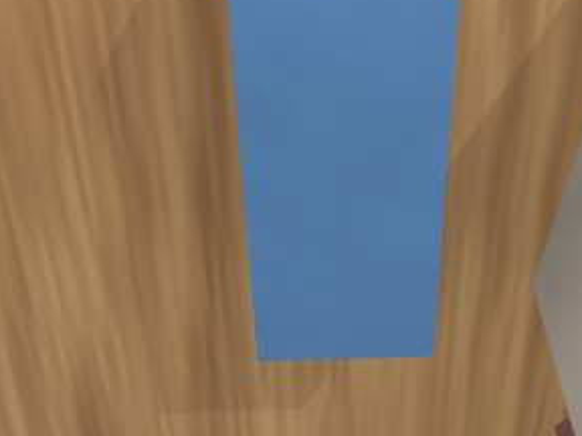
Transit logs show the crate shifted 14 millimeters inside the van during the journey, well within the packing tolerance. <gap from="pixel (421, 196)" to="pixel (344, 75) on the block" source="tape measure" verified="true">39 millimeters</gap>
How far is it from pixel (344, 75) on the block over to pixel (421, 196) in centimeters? 3.9 centimetres
